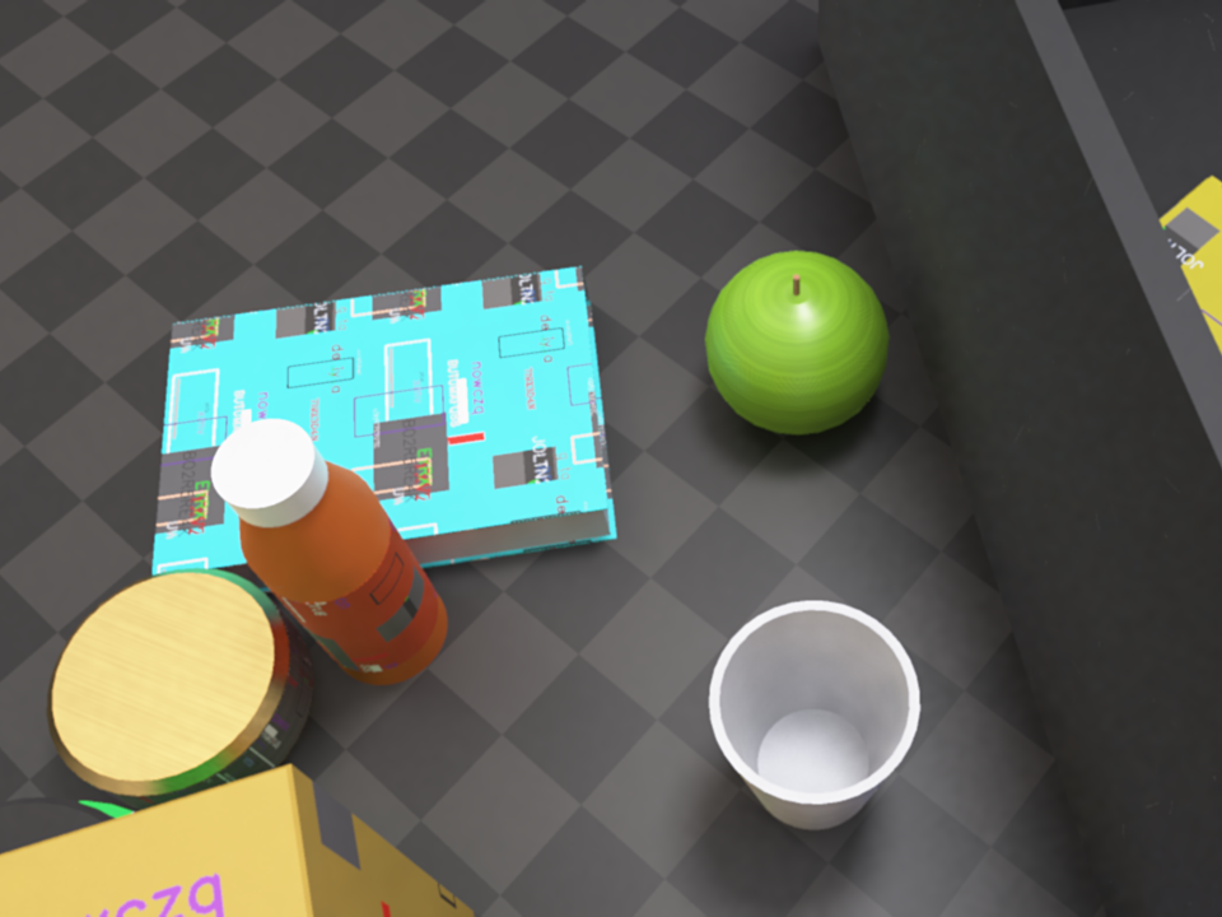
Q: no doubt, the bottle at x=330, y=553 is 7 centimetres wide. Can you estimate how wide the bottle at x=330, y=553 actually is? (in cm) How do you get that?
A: True size = 7.0 cm (your figure)
Answer: 7.0 cm
